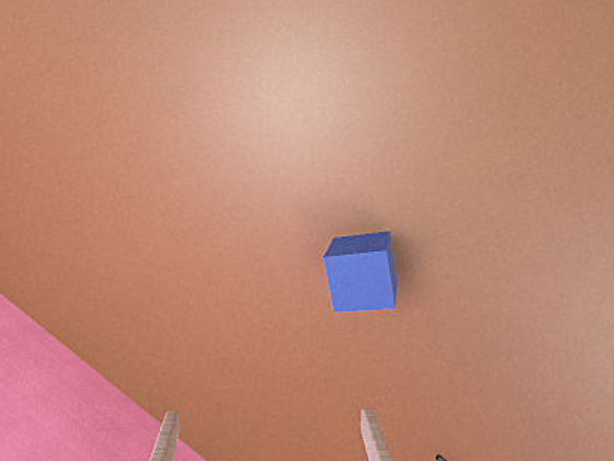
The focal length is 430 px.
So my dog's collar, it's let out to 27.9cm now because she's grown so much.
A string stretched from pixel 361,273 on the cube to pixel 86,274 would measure 20.8cm.
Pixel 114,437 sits 30cm from the camera.
